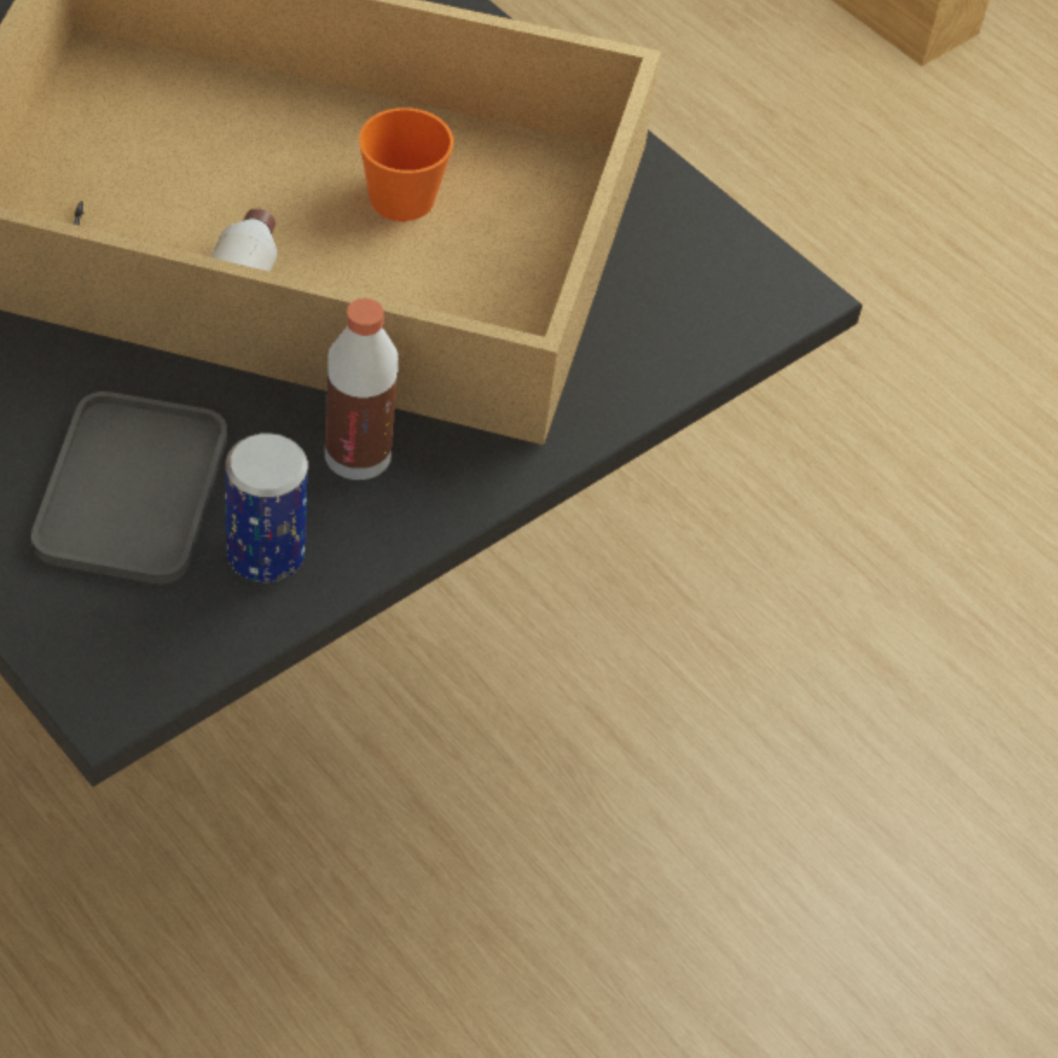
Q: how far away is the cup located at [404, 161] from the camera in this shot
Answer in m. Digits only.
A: 2.36
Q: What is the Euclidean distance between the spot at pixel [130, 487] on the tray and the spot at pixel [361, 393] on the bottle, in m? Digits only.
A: 0.22
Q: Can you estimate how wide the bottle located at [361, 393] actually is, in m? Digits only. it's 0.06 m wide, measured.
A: 0.06
